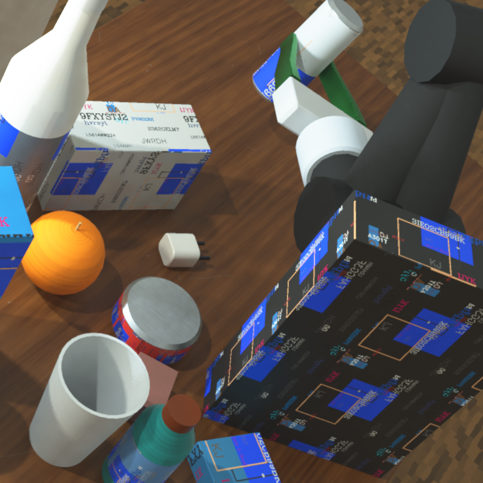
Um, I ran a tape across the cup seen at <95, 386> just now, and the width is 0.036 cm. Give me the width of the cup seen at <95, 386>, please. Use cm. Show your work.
0.036 cm can't be right, so I'll go by the picture.
Depth ≈ 99.8 cm
Endpoints: (54, 367), (113, 433)
Size in pixels = √((113 - 54)² + (433 - 367)²) = 89 px
Focal length ≈ 1220 px
Physical size = depth · size in pixels / focal length = 99.8 · 89 / 1220 = 7.3 cm
